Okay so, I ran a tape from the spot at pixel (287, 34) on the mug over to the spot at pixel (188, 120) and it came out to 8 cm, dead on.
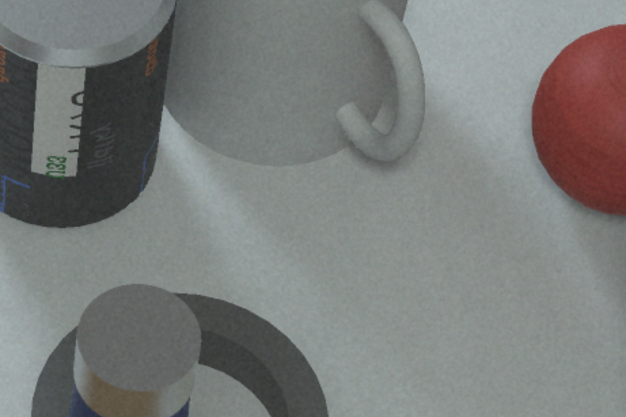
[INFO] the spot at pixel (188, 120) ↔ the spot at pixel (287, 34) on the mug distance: 8 cm.
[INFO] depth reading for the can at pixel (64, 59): 96 cm.
